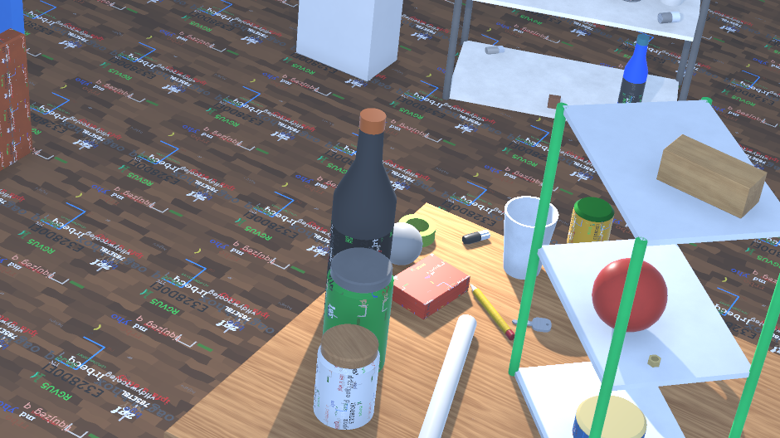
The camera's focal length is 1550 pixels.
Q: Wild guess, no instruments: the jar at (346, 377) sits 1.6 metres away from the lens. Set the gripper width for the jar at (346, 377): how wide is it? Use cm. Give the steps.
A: Depth ≈ 175.8 cm
Endpoints: (316, 374), (377, 379)
Span in the image = √((377 - 316)² + (379 - 374)²) = 61 px
Physical span = depth · span in the image / focal length = 175.8 · 61 / 1550 = 6.9 cm
